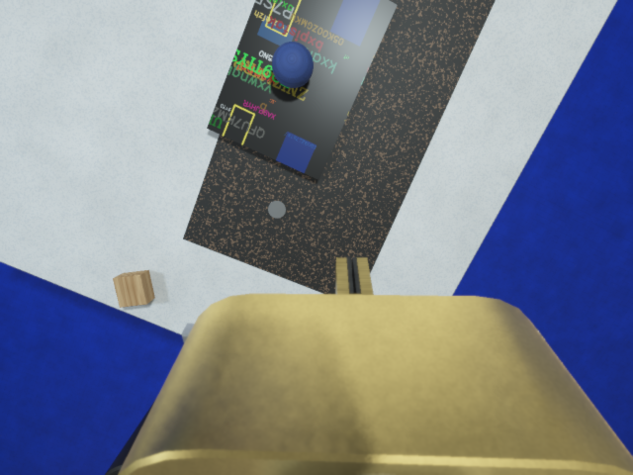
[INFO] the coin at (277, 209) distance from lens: 39 centimeters
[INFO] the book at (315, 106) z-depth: 36 centimeters
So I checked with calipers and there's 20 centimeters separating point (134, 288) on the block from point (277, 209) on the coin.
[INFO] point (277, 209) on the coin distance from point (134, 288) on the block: 20 centimeters
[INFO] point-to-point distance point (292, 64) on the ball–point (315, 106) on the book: 6 centimeters
